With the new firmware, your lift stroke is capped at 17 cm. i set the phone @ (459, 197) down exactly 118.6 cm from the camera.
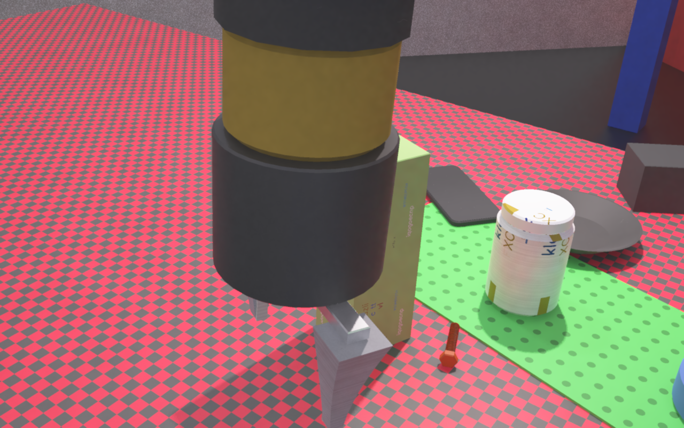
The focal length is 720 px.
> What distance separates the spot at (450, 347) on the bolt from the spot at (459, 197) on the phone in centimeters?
38.8
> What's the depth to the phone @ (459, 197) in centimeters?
118.6
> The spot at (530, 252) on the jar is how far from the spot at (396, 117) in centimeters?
69.9
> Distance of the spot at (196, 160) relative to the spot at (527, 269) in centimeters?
66.3
